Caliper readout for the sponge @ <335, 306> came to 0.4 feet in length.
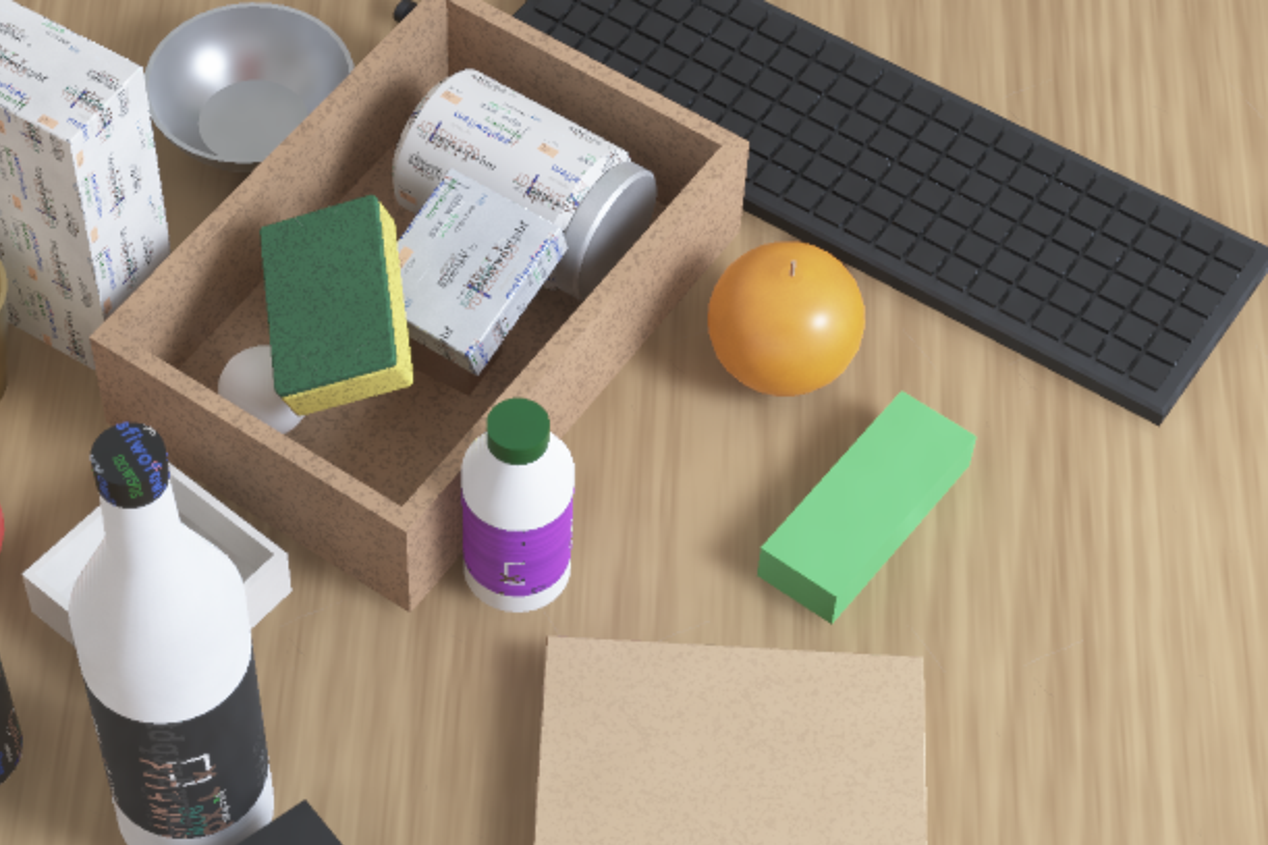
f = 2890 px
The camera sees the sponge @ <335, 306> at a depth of 5.7 feet.
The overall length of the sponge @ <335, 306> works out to 0.4 feet.
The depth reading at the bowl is 6.5 feet.
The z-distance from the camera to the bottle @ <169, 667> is 4.8 feet.
